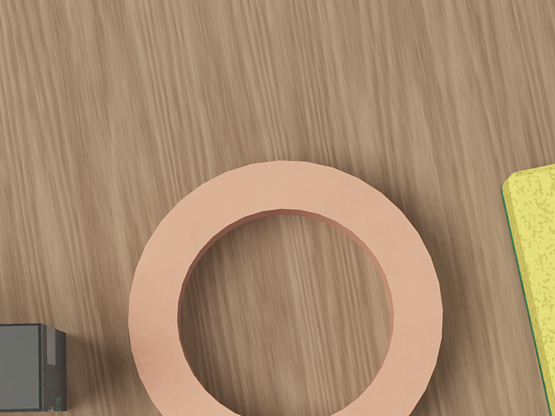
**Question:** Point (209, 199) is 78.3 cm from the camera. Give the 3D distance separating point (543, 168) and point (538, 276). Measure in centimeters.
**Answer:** 3.8 cm

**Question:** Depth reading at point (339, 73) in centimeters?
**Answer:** 81.1 cm

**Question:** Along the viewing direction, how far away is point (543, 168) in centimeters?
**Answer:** 77.8 cm

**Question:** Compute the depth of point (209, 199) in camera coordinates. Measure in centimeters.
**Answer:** 78.3 cm

